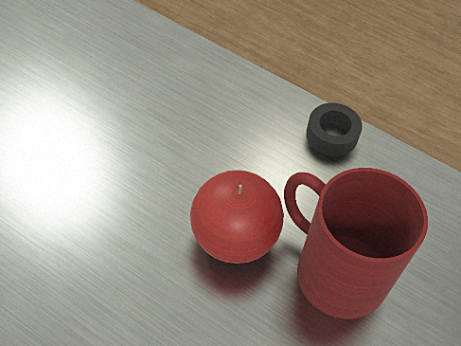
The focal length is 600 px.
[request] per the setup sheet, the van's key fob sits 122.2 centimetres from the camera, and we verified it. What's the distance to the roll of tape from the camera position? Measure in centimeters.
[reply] 57.6
